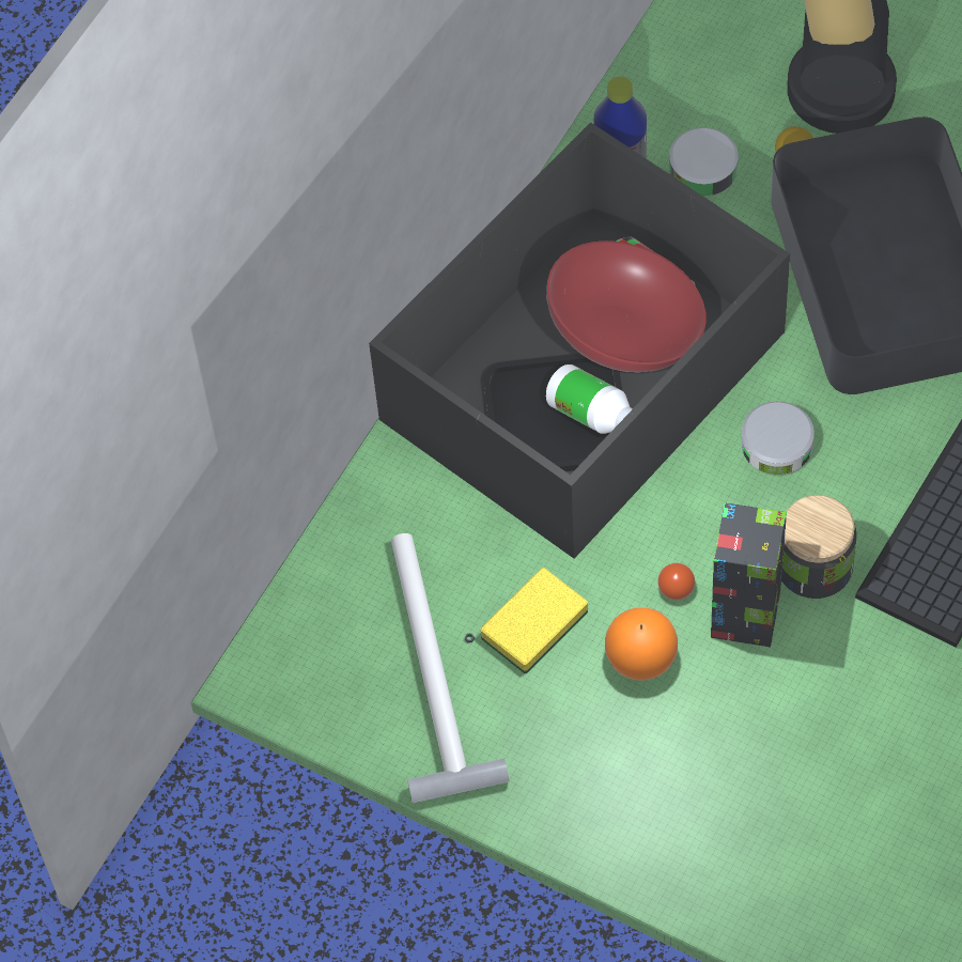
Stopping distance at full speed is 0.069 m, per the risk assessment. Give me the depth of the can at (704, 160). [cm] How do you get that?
Physical span ≈ 9.0 cm
Edges: (676, 140), (735, 179)
Span in the image = sqrt((735 - 676)^2 + (179 - 140)^2) = 71 px
Focal length ≈ 3310 px
Distance from the camera = focal length * physical span / span in the image = 3310 * 9.0 / 71 = 419.6 cm
